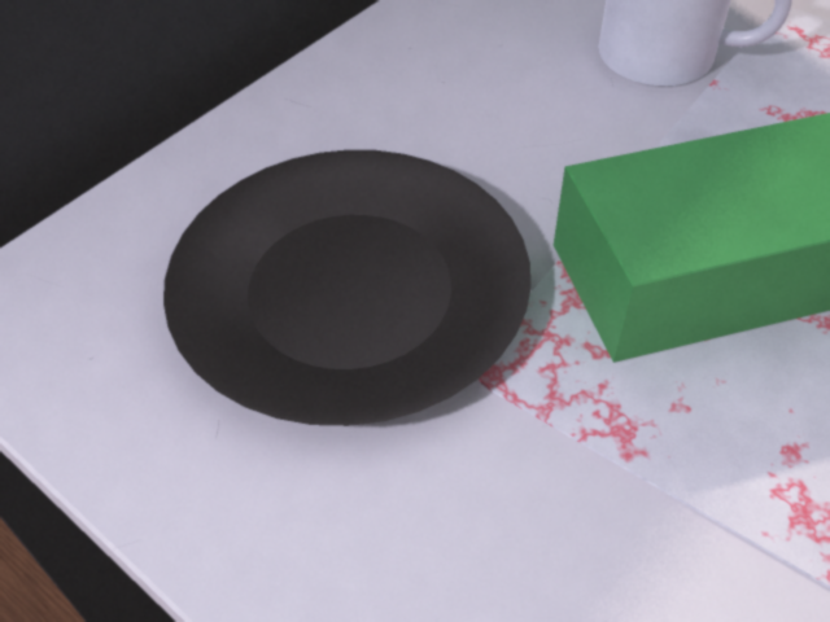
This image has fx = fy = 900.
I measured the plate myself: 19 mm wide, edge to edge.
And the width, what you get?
It looks closer to 19 cm, so I'd double-check that 19 mm.
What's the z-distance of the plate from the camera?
Around 48.7 cm.
